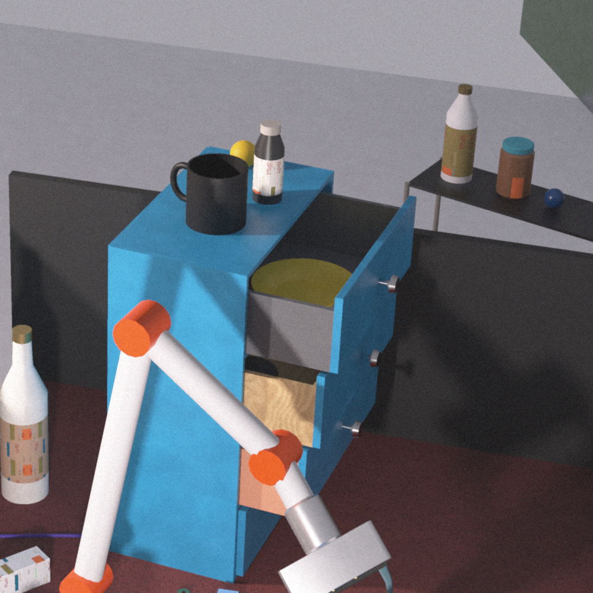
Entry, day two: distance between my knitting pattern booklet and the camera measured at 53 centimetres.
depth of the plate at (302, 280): 289 centimetres
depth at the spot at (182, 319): 270 centimetres
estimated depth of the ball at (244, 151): 291 centimetres
